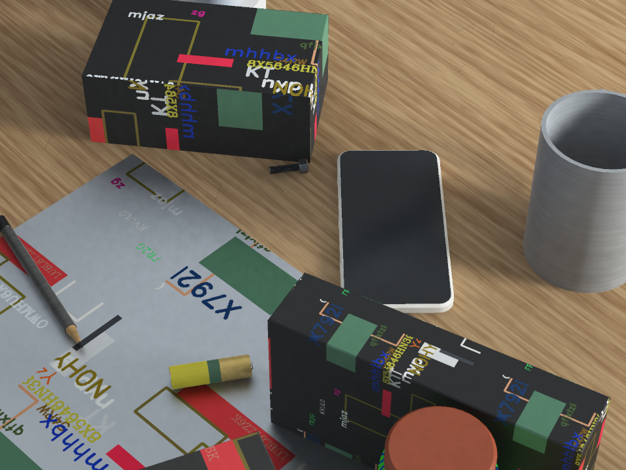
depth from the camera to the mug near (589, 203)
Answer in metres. 0.876
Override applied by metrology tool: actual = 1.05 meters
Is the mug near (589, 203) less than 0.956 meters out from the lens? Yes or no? No
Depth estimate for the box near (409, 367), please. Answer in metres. 0.918
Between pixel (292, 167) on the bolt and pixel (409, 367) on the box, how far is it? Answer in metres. 0.334
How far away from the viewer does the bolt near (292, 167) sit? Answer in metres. 1.209
